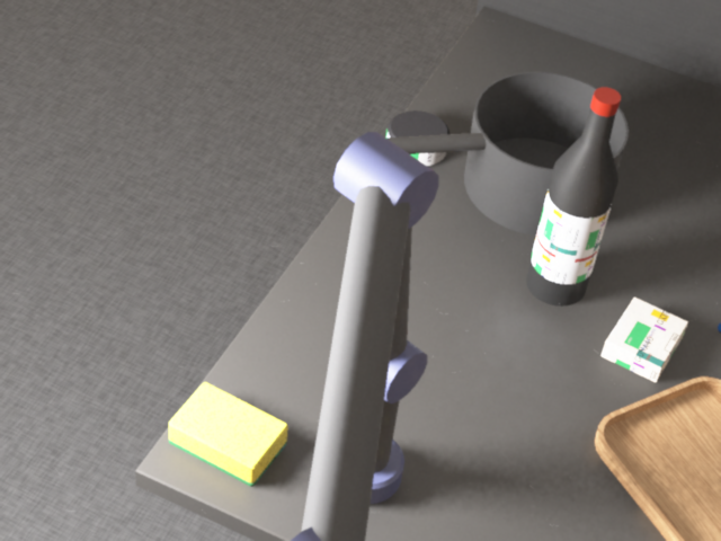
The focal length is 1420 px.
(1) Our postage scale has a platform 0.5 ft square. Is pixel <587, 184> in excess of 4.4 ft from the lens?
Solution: yep
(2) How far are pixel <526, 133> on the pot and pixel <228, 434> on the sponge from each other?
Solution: approximately 2.2 ft
